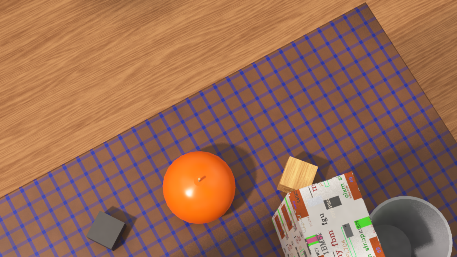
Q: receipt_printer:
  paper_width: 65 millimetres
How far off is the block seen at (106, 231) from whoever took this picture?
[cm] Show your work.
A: True span ~ 3.4 cm
Edge pixels: (92, 223), (120, 238)
Apparent span = sqrt((120 - 92)**2 + (238 - 223)**2) = 32 px
Focal length ~ 770 px
Distance from the camera = focal length * true span / apparent span = 770 * 3.4 / 32 = 81.8 cm
